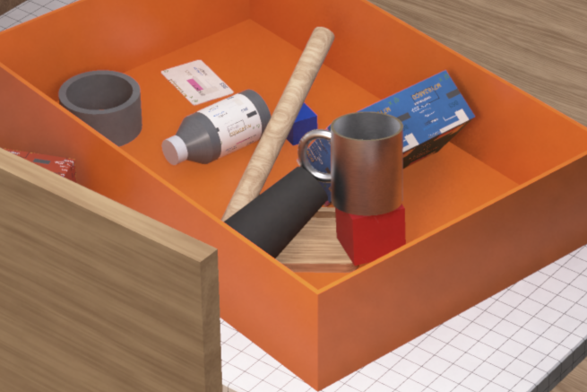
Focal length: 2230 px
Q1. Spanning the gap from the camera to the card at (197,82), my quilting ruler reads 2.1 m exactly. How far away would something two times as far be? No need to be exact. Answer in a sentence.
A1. It works out to 4.2 m.

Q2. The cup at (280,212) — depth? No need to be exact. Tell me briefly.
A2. 1.8 m from the camera.

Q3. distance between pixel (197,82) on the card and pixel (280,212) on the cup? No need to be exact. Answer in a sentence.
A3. It comes to 0.3 m.

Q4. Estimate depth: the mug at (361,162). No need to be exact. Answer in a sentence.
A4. It's 1.8 m away.

